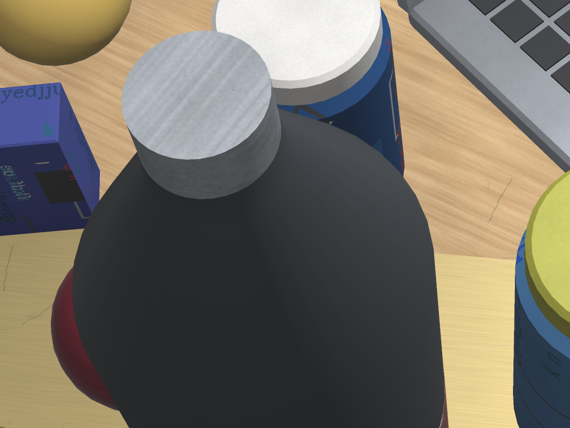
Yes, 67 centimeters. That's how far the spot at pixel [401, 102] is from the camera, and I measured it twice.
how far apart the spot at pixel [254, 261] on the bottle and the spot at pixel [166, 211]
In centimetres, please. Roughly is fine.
2

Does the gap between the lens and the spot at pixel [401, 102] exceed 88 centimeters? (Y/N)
N.

